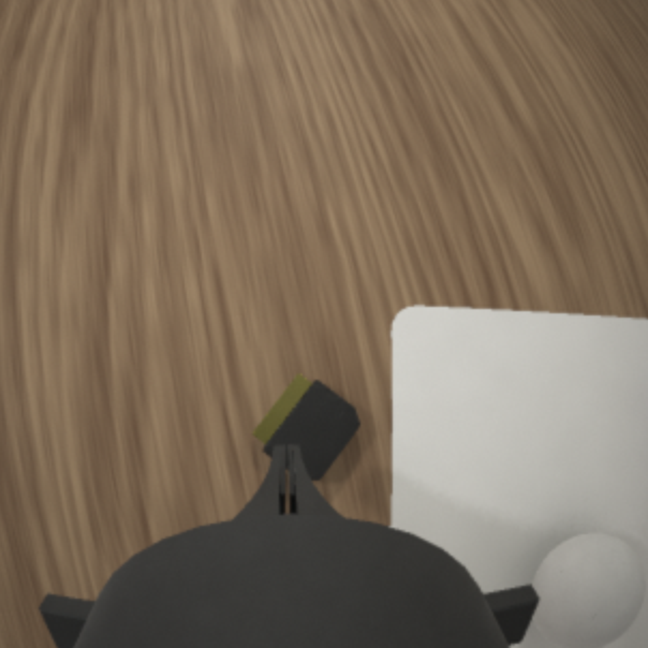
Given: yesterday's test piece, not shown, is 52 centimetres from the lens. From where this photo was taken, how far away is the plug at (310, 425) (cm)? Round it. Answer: ~18 centimetres
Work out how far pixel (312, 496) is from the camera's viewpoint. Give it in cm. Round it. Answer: ~11 centimetres
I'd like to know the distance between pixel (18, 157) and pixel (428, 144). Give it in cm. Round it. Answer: ~23 centimetres
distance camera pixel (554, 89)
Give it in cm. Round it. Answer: ~26 centimetres
